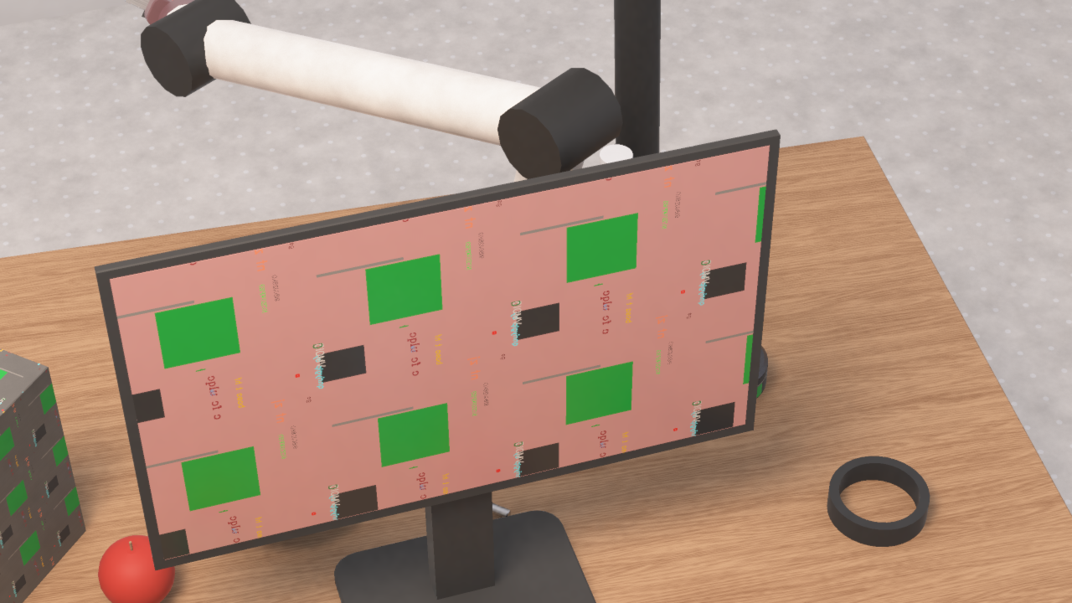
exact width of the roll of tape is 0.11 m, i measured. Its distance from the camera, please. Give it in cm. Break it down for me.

Real size = 11.0 cm (from the question)
Edge pixels: (828, 494), (928, 508)
Size in the image = √((928 - 828)² + (508 - 494)²) = 101 px
Focal length ≈ 2060 px
Distance = focal length × real size / size in the image = 2060 × 11.0 / 101 = 224.4 cm
